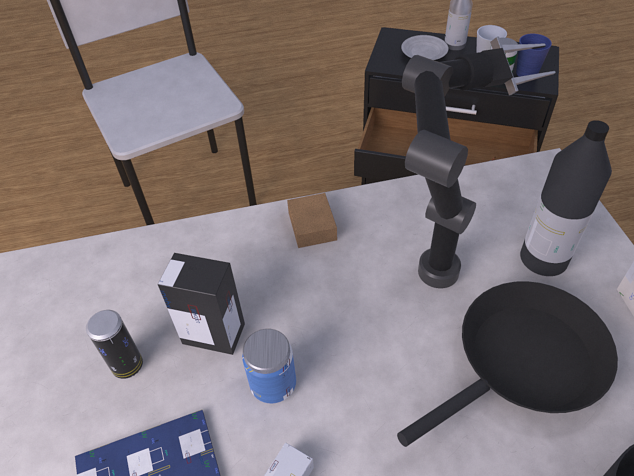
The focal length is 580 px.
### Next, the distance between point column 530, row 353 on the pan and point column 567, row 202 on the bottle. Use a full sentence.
Between point column 530, row 353 on the pan and point column 567, row 202 on the bottle, the distance is 255 millimeters.

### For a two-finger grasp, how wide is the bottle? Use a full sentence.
The bottle has a width of 86 millimeters.

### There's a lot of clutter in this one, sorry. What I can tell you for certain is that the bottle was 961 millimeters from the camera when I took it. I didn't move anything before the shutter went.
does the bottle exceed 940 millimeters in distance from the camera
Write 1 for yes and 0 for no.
1

